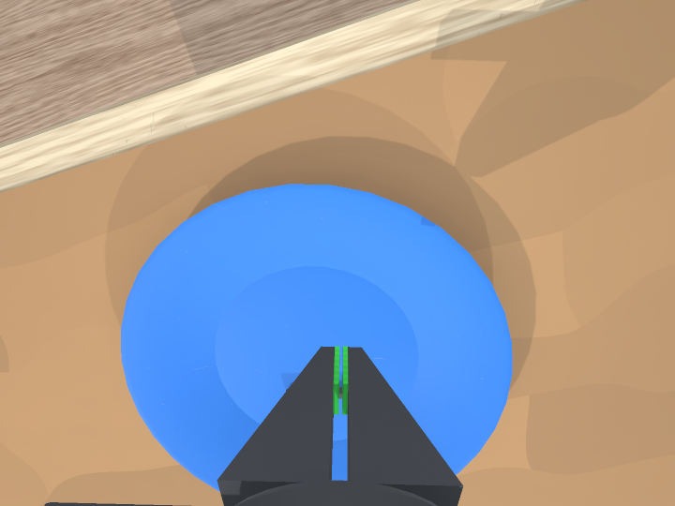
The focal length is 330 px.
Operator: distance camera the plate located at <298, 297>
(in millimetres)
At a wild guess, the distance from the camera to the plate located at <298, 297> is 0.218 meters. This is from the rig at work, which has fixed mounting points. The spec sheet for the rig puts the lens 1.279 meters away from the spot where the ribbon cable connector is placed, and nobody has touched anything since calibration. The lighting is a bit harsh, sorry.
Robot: 184
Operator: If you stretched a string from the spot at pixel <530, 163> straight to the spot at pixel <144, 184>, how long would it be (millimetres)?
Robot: 193
